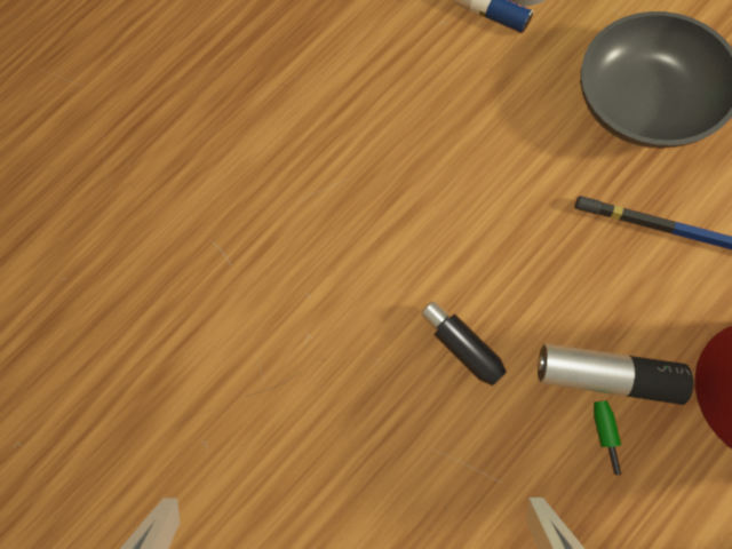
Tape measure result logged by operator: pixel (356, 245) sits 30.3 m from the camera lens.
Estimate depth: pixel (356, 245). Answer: About 30.3 cm, going by the photo. Is 30.3 m a typo?
